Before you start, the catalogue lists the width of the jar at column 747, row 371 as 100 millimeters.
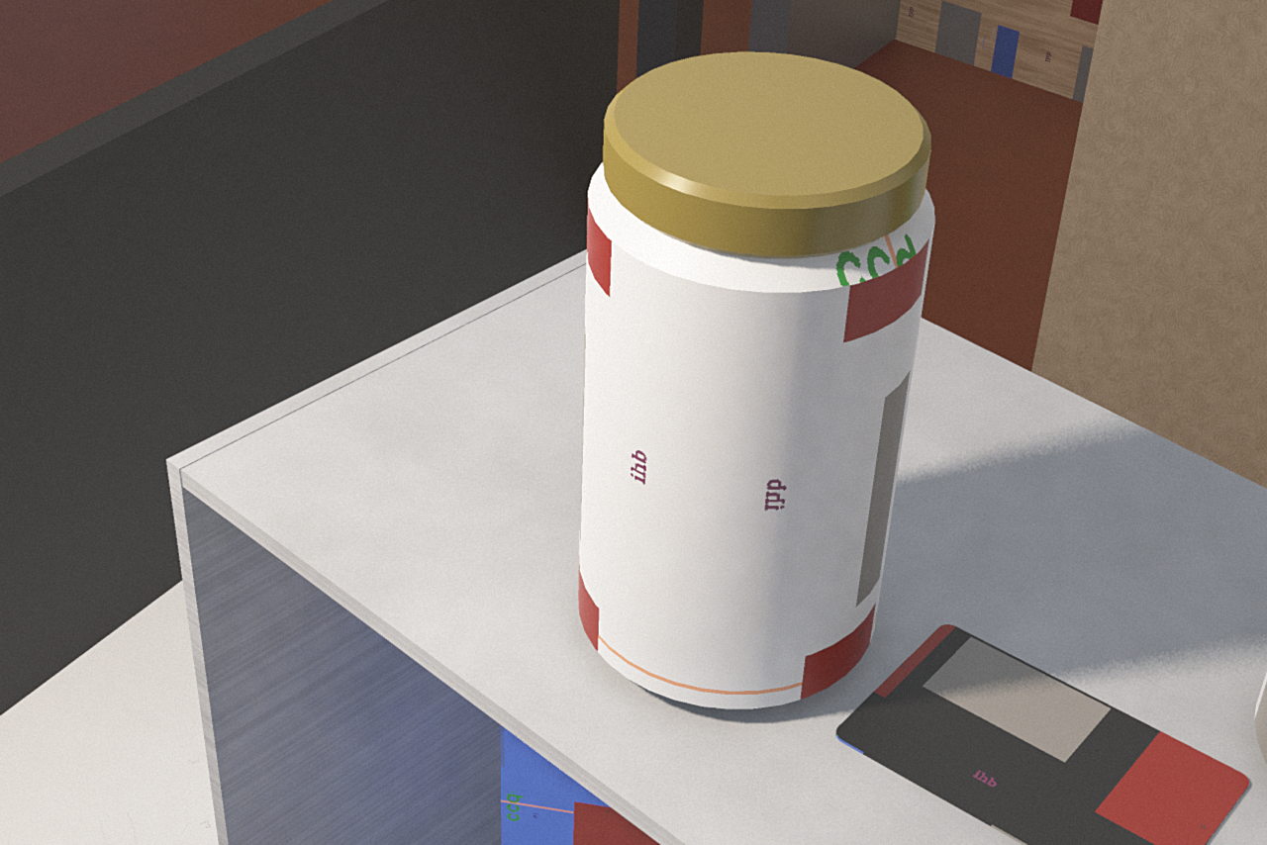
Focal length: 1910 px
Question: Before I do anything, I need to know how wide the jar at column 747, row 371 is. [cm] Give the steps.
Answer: Real size ~ 10.0 cm (from the question)
Answer: 10.0 cm
